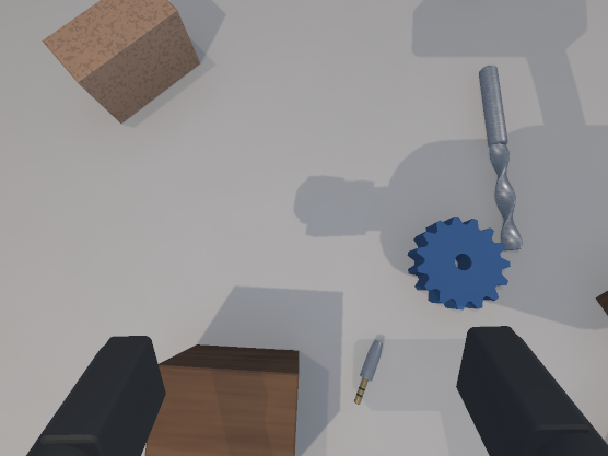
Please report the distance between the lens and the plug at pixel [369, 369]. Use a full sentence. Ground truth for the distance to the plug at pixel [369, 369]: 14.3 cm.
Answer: In camera coordinates, the plug at pixel [369, 369] has a depth of 14.3 cm.
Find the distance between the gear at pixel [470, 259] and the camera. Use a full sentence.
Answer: The distance from the camera to the gear at pixel [470, 259] is 14.4 cm.
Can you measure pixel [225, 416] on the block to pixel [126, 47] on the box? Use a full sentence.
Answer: As the crow flies, pixel [225, 416] on the block to pixel [126, 47] on the box is 13.9 cm.
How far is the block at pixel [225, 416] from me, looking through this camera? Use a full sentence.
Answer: The range from the camera to the block at pixel [225, 416] is 10.4 cm.
